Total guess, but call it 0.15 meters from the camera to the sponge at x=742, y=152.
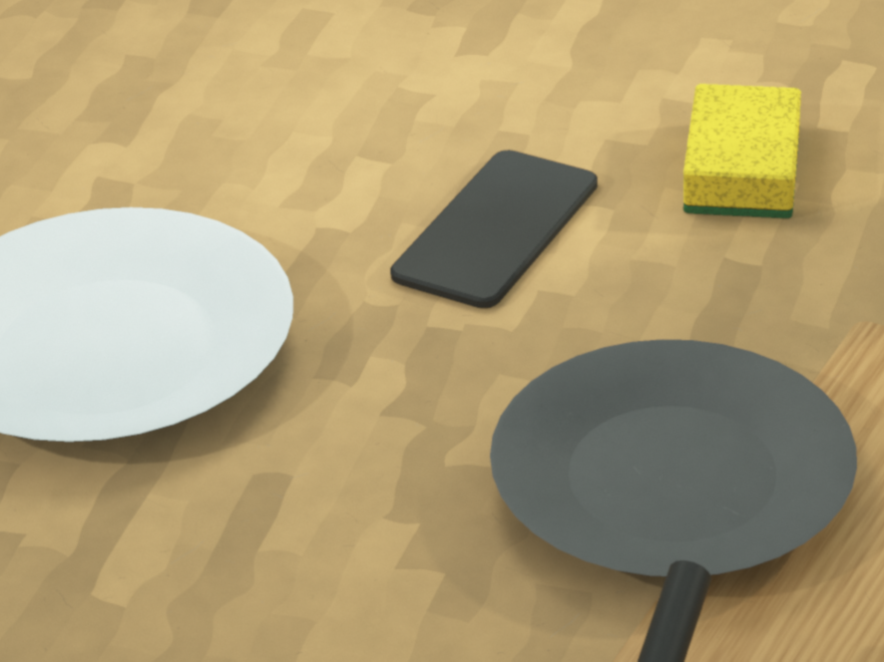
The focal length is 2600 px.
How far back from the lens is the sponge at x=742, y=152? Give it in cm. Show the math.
Real size ~ 6.9 cm
Edge pixels: (687, 148), (796, 153)
Apparent size = sqrt((796 - 687)**2 + (153 - 148)**2) = 109 px
Depth = focal length * real size / apparent size = 2600 * 6.9 / 109 = 164.6 cm
